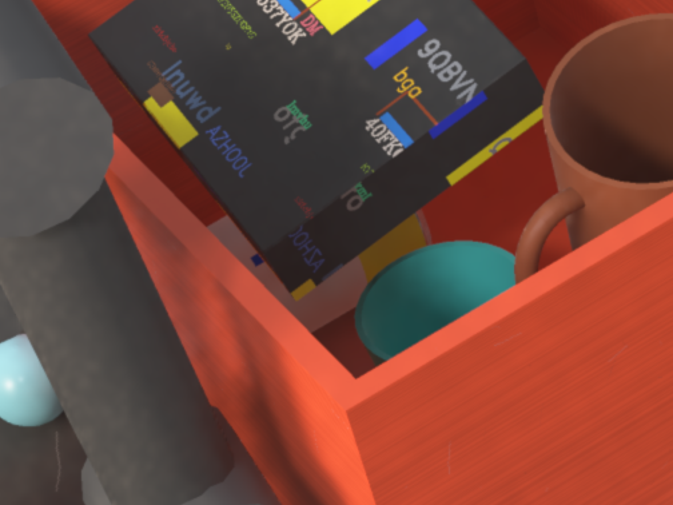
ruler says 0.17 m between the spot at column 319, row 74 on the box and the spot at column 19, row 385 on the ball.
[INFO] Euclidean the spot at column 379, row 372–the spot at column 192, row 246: 0.09 m
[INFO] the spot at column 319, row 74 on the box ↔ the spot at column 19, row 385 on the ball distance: 0.17 m
